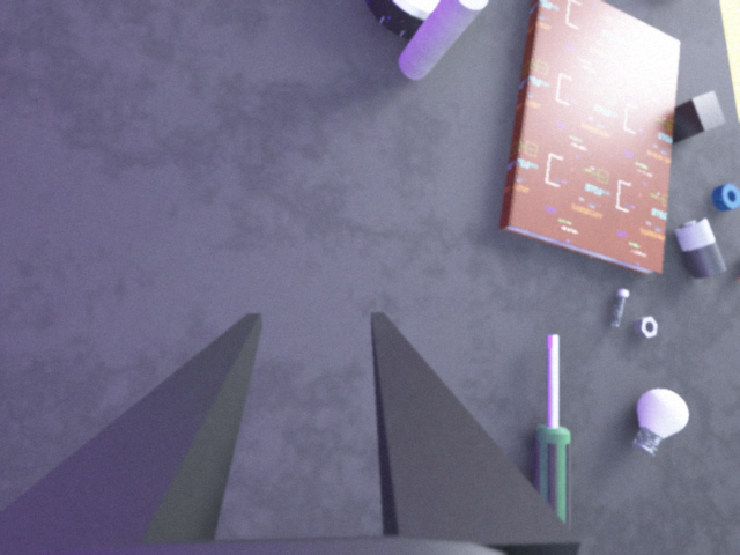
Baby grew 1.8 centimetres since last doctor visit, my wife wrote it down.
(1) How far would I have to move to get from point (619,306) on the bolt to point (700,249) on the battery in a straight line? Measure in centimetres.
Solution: Measured in 3D, the distance from point (619,306) on the bolt to point (700,249) on the battery is 10 centimetres.
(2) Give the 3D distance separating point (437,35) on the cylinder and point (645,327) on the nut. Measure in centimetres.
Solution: Taking depth into account, point (437,35) on the cylinder and point (645,327) on the nut are 30.7 centimetres apart.
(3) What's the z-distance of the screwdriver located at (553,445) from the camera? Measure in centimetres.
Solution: Relative to the camera, the screwdriver located at (553,445) sits at a depth of 34.9 centimetres.
